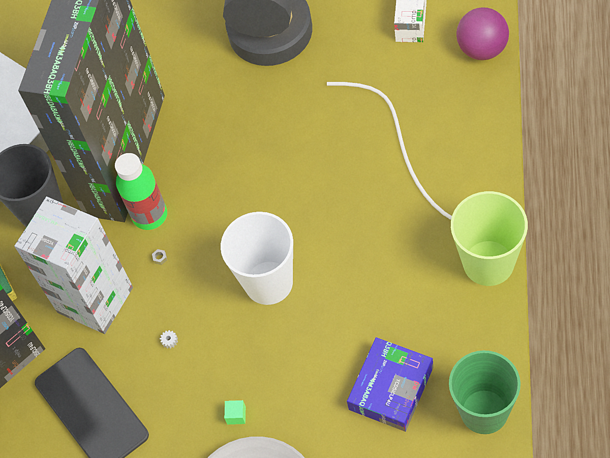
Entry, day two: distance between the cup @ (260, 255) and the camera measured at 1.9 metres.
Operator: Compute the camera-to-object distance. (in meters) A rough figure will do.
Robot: 1.9
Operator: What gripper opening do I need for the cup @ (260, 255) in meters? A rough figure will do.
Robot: 0.1
